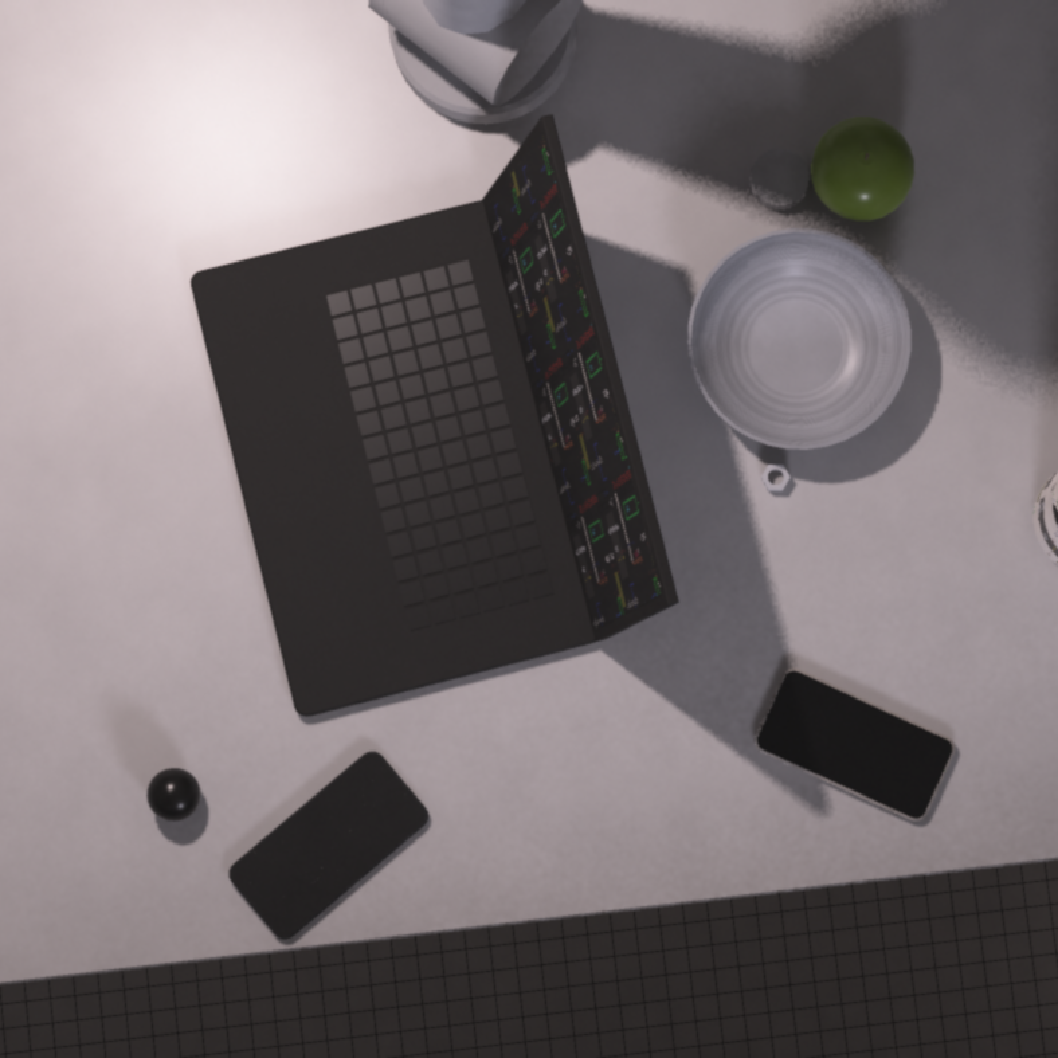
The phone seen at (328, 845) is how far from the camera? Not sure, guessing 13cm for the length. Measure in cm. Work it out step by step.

Actual span ≈ 14.4 cm
Edges: (254, 907), (403, 782)
Span in the image = √((403 − 254)² + (907 − 782)²) = 194 px
Focal length ≈ 2790 px
Depth = focal length × actual span ÷ span in the image = 2790 × 14.4 ÷ 194 = 207.1 cm
